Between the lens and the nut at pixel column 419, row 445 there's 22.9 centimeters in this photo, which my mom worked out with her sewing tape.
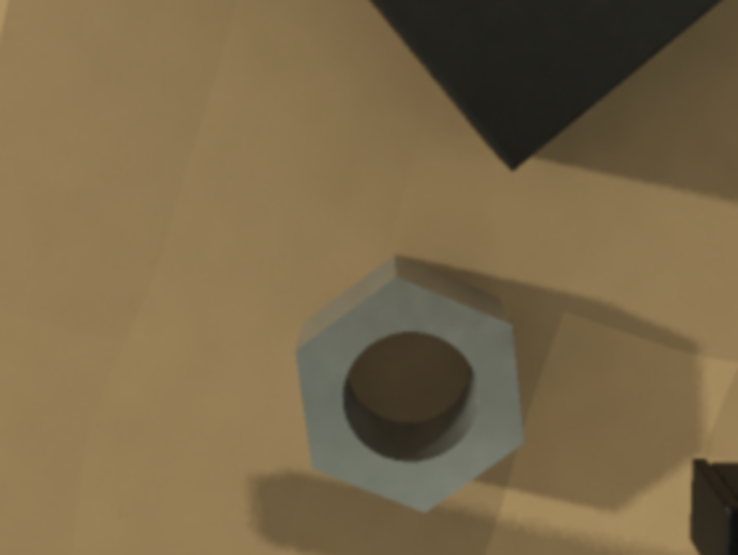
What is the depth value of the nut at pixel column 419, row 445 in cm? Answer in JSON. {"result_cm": 22.9}
